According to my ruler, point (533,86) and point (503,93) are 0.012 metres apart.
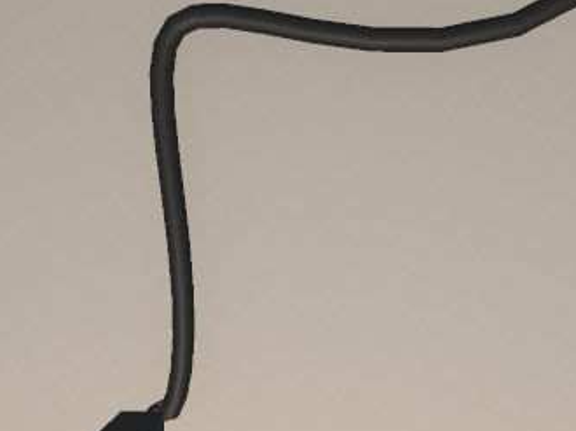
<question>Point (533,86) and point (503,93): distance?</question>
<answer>0.012 metres</answer>
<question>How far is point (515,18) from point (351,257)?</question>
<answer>0.115 metres</answer>
